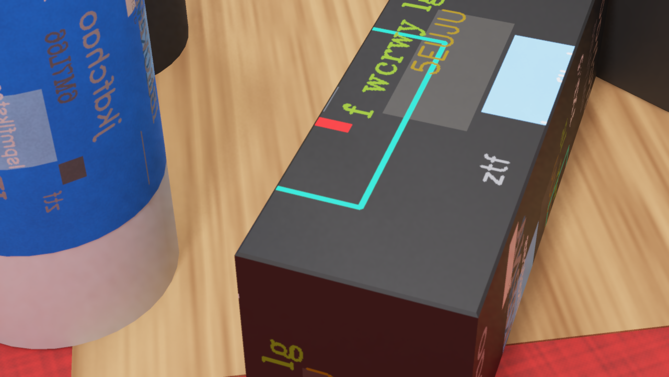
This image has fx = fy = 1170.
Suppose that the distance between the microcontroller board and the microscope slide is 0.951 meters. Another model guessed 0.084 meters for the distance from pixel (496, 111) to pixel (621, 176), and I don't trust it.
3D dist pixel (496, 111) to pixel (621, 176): 0.096 meters
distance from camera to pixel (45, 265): 0.337 meters
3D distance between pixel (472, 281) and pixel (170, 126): 0.185 meters
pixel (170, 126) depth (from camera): 0.44 meters
